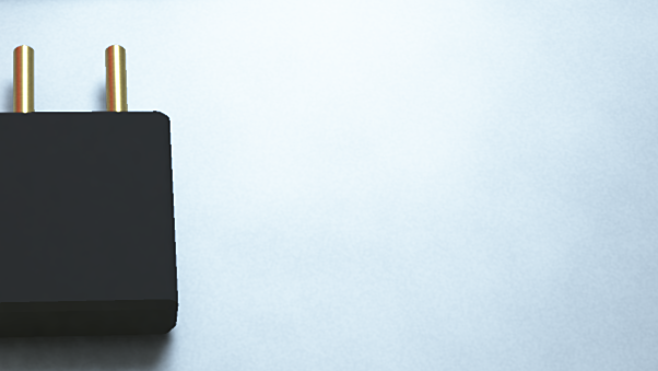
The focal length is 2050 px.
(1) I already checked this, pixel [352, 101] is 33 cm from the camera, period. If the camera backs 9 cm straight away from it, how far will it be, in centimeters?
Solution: 42 cm
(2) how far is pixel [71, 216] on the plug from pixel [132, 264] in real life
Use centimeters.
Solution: 1.2 cm
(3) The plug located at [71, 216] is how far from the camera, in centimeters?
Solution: 30.2 cm
